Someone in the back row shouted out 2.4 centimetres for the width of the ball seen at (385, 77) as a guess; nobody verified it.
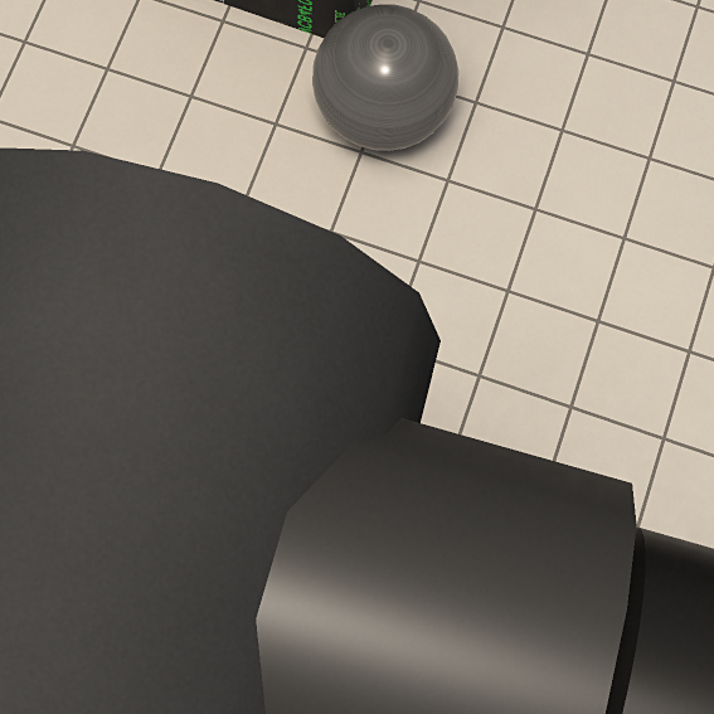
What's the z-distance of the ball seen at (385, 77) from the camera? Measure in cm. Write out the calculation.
Real size ≈ 3.9 cm
Edge pixels: (312, 77), (457, 77)
Size in pixels = 457 − 312 = 145 px
Focal length ≈ 1950 px
Distance from the camera = focal length × real size / size in pixels = 1950 × 3.9 / 145 = 52.4 cm
